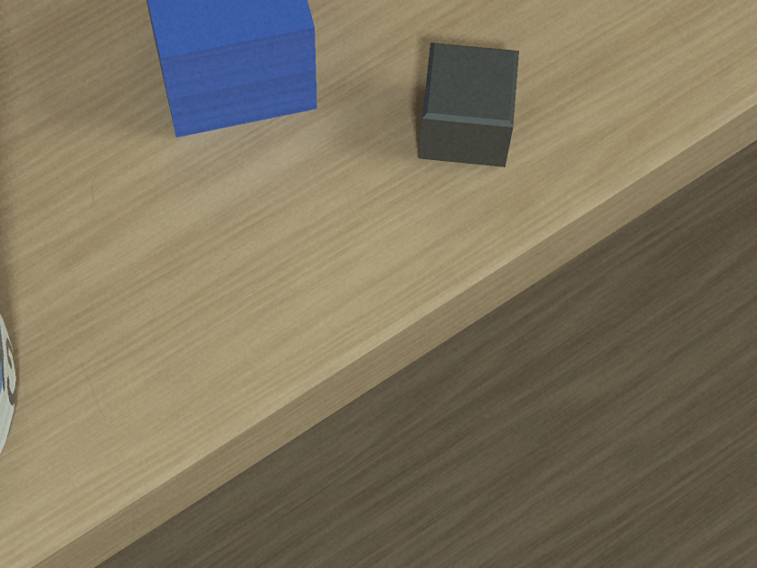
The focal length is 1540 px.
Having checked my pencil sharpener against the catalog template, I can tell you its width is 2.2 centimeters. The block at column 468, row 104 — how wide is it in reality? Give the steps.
Distance: about 35.7 cm
Edges: (425, 100), (514, 109)
Size in pixels = sqrt((514 - 425)^2 + (109 - 100)^2) = 89 px
Physical size = distance * size in pixels / focal length = 35.7 * 89 / 1540 = 2.1 cm
